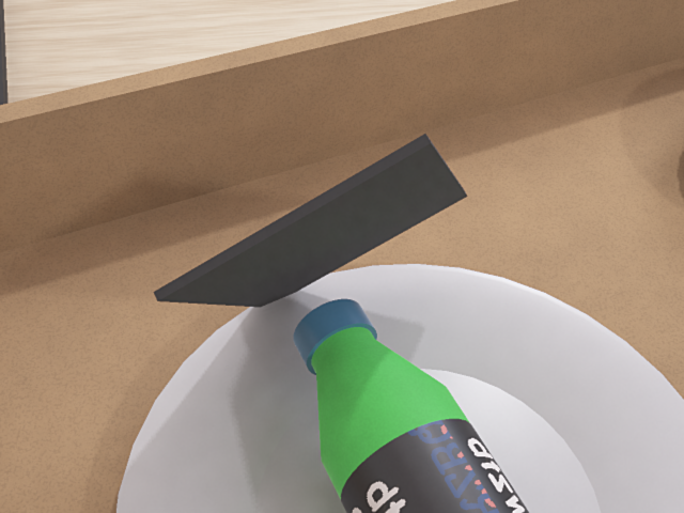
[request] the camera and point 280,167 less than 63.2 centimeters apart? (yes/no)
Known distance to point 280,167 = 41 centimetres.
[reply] Yes.
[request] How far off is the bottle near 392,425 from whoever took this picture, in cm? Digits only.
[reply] 24.7
